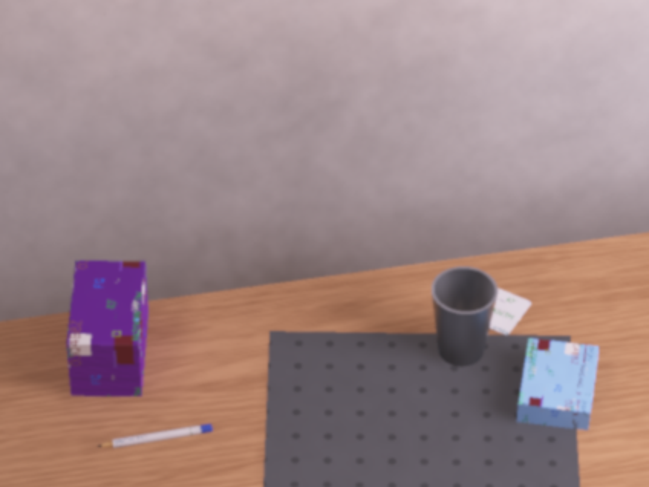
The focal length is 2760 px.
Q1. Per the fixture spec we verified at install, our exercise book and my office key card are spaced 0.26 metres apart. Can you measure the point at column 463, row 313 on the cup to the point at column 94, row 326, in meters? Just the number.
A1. 0.36

